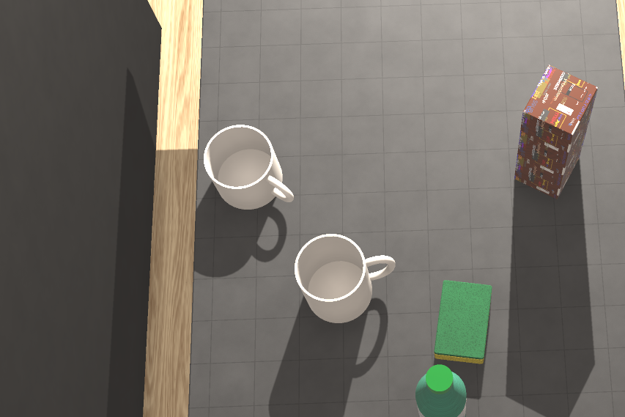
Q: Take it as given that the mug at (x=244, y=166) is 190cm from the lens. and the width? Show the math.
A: Depth ~ 190.0 cm, as given
Edge pixels: (214, 183), (276, 157)
Apparent span = sqrt((276 - 214)**2 + (183 - 157)**2) = 67 px
Focal length ~ 1060 px
Actual span = depth * apparent span / focal length = 190.0 * 67 / 1060 = 12.0 cm
